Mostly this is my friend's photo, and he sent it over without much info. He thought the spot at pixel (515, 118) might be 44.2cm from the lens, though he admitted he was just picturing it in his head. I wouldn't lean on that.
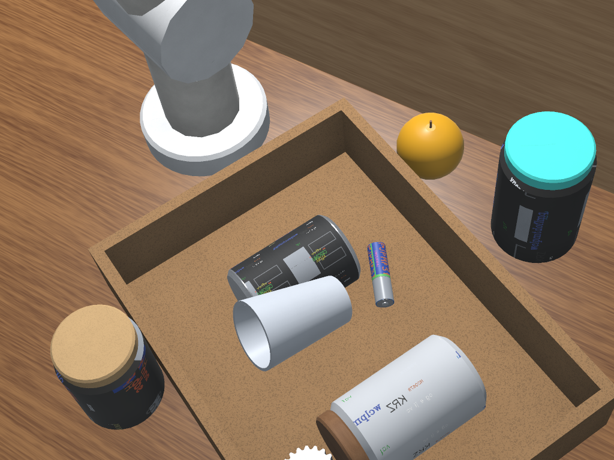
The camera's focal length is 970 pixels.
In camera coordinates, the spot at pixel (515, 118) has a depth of 134cm.
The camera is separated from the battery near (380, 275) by 94.4cm.
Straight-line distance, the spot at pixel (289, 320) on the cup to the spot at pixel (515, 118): 63.4cm.
